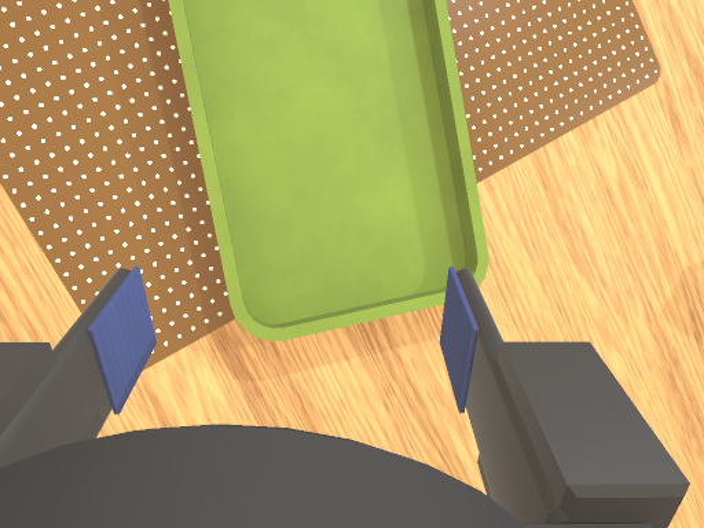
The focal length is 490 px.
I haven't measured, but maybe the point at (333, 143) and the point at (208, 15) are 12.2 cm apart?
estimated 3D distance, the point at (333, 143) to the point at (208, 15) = 10.3 cm
